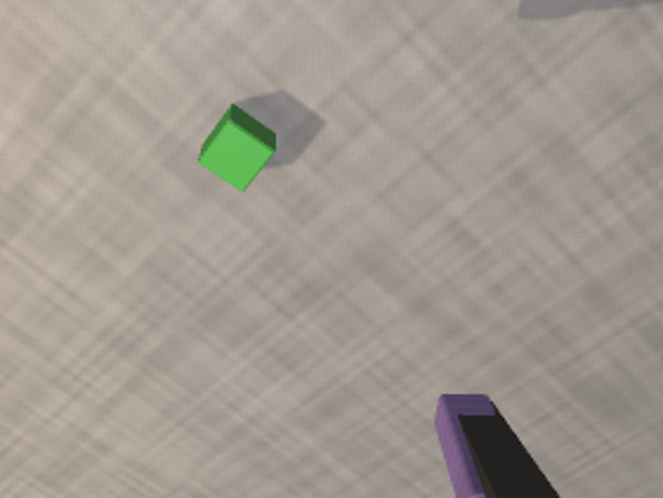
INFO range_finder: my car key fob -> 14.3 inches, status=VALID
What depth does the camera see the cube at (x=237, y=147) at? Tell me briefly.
Roughly 8.4 inches.

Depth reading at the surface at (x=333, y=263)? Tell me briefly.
I'd say 10.1 inches.

